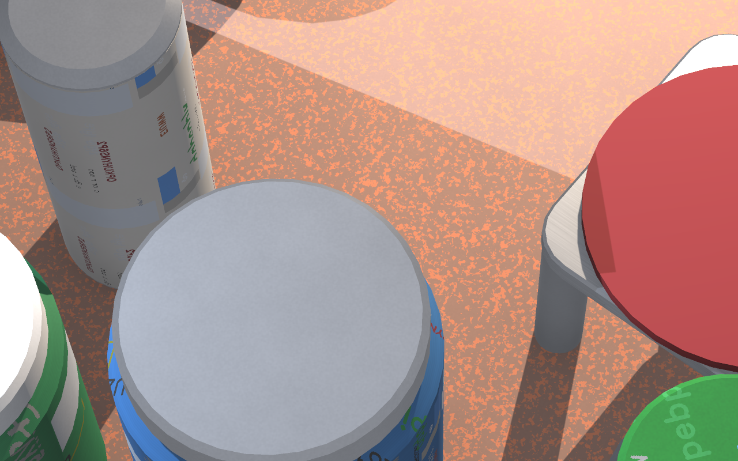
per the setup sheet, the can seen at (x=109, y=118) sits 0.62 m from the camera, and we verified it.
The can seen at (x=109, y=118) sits 0.62 m from the camera.
